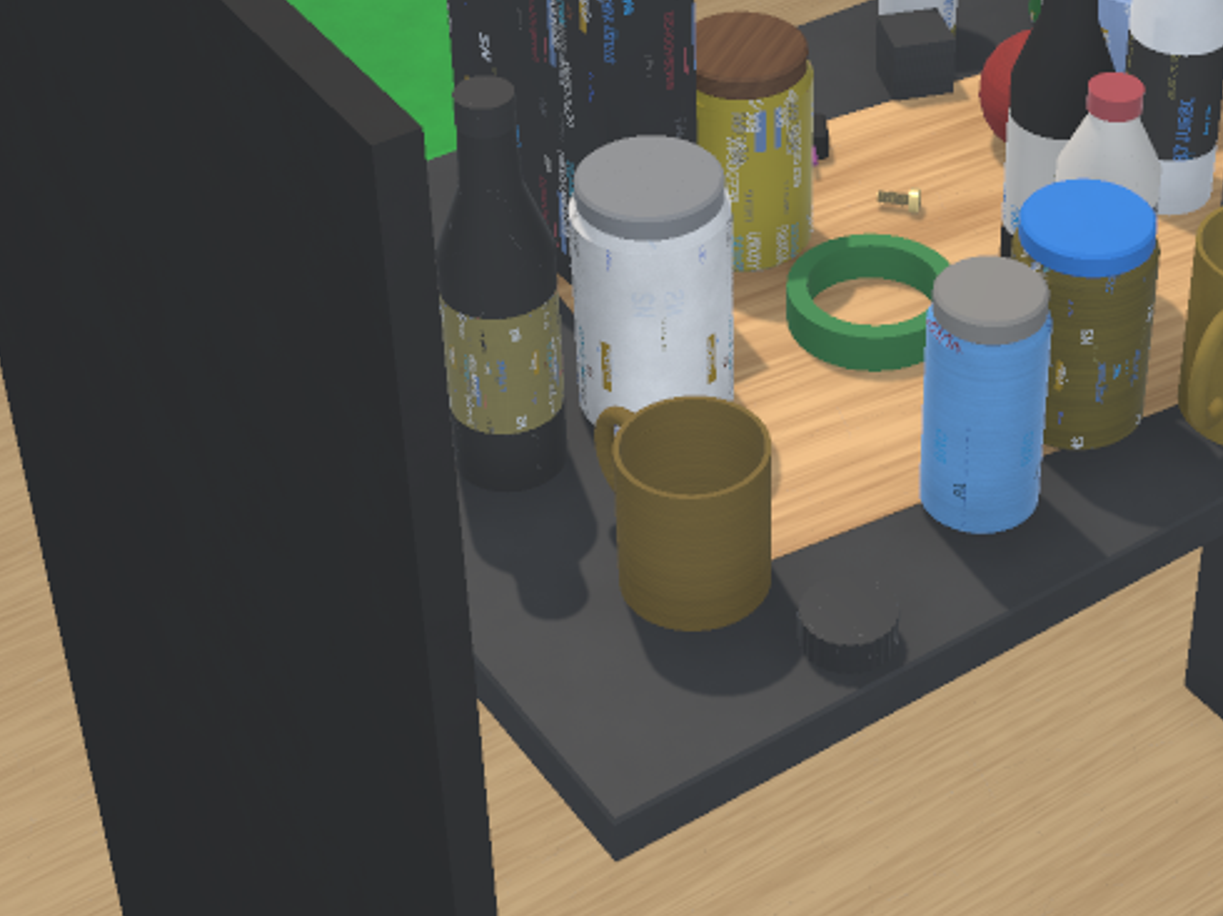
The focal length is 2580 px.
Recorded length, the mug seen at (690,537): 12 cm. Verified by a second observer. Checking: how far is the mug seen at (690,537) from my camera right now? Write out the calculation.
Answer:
Real size ≈ 12.0 cm (as stated)
Endpoints: (676, 397), (711, 626)
Apparent size = sqrt((711 - 676)^2 + (626 - 397)^2) = 232 px
Distance from the camera = focal length * real size / apparent size = 2580 * 12.0 / 232 = 133.4 cm
